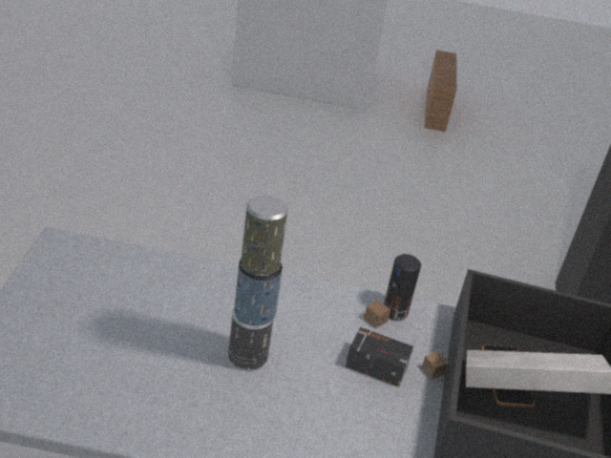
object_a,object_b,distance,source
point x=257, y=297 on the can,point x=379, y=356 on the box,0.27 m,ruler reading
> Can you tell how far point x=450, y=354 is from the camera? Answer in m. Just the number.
1.57
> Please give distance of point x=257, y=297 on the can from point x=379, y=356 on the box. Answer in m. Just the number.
0.27
